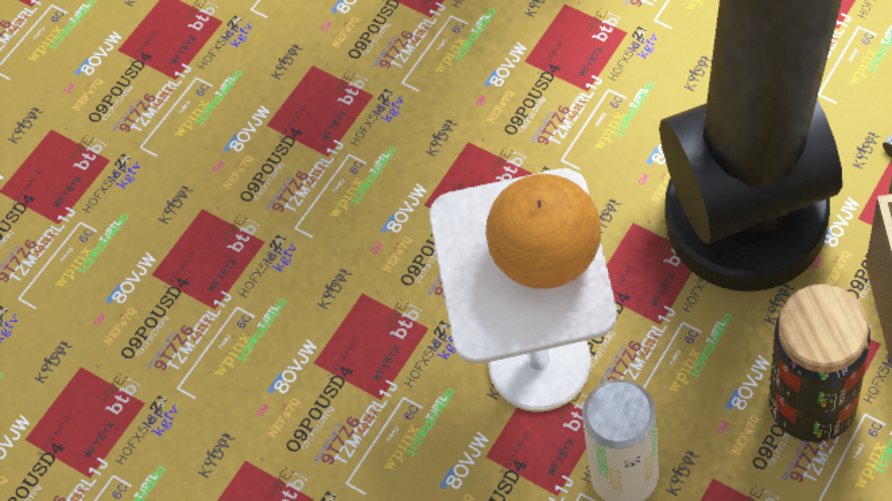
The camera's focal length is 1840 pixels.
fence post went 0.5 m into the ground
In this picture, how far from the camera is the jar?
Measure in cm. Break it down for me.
True size ≈ 6.7 cm
Edges: (773, 358), (864, 367)
Size in the image = √((864 − 773)² + (367 − 358)²) = 91 px
Distance = focal length × true size / size in the image = 1840 × 6.7 / 91 = 135.5 cm
